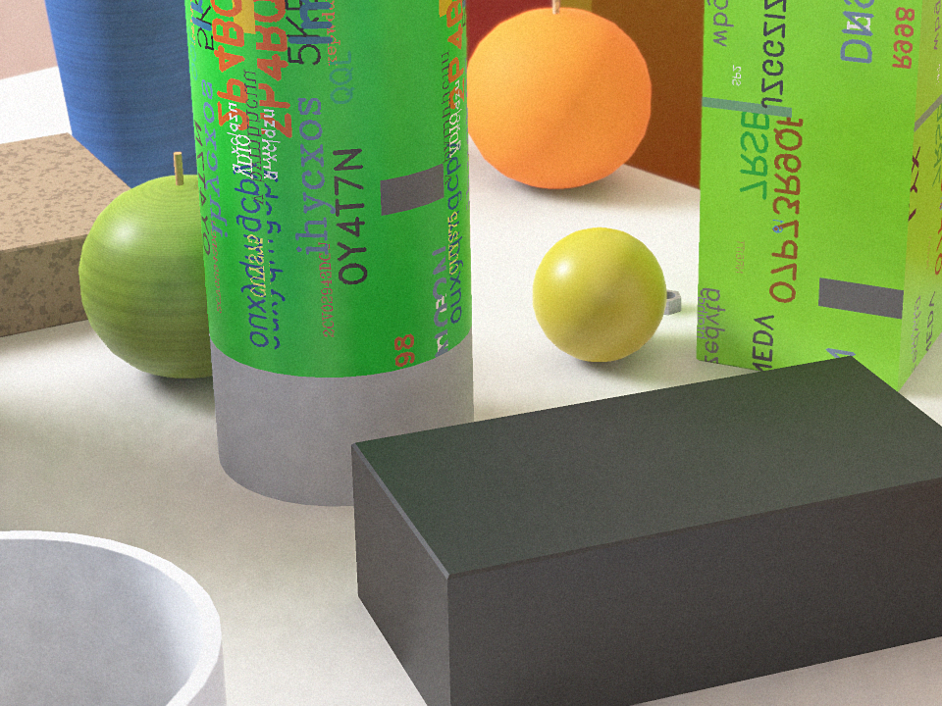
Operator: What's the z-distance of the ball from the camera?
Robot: ~27.3 in
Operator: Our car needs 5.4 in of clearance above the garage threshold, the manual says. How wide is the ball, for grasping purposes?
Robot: ~1.6 in
